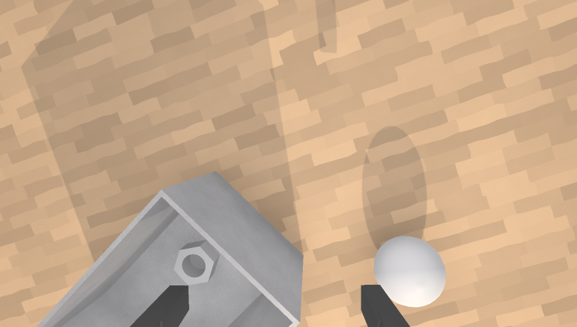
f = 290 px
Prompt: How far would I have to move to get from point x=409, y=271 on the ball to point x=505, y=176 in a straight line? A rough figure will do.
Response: 10 cm.

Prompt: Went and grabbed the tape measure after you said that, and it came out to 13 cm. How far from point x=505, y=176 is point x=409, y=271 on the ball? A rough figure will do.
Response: 13 cm.

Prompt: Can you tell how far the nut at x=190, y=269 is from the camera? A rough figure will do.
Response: 28 cm.

